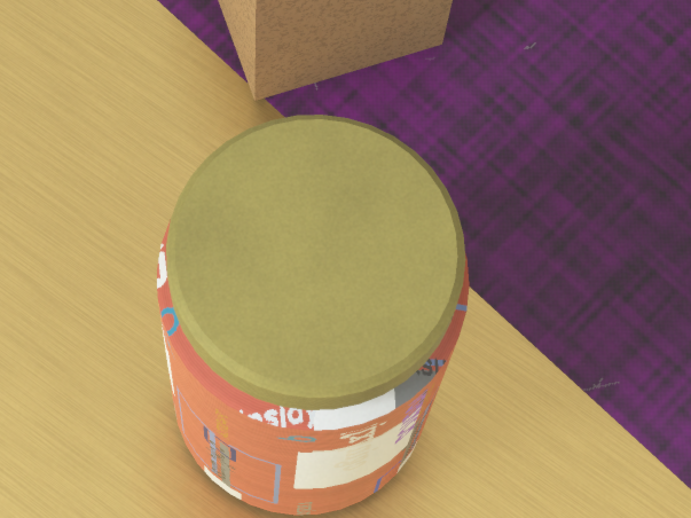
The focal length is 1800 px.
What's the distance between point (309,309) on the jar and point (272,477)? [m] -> About 0.078 m
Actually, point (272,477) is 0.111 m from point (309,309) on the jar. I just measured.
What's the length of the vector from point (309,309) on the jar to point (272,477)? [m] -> 0.111 m
